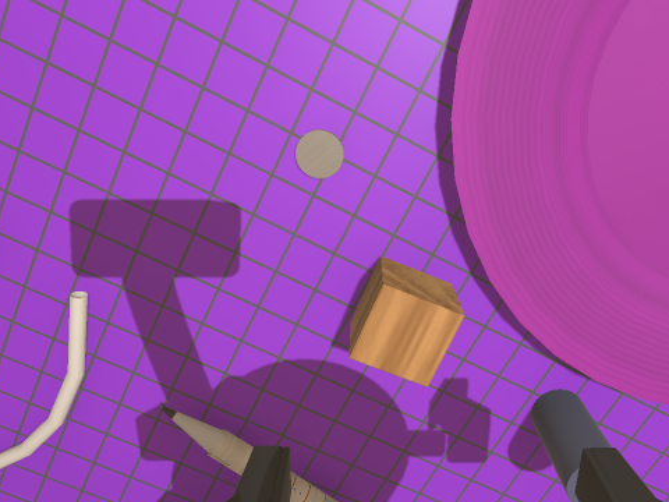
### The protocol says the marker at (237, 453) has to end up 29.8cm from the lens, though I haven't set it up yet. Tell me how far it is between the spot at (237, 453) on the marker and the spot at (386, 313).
10.3cm

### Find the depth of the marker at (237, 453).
24.5cm

